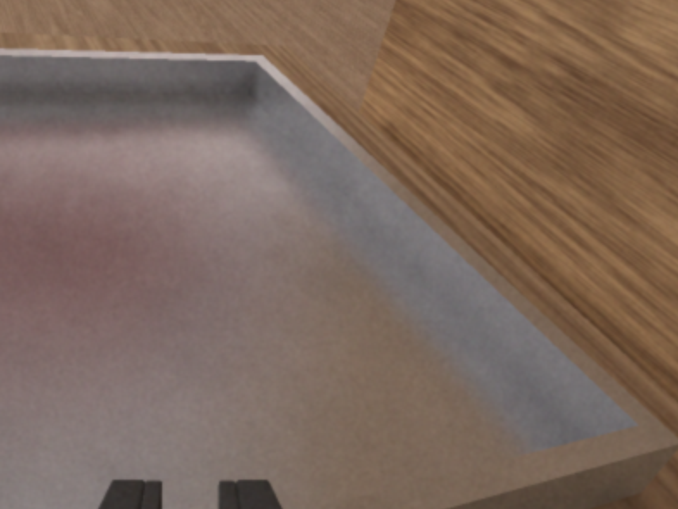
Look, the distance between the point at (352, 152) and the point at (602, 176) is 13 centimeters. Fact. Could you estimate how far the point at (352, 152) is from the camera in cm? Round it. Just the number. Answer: 29
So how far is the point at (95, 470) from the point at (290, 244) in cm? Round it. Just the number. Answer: 12
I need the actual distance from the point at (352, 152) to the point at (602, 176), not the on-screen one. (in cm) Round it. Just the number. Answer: 13
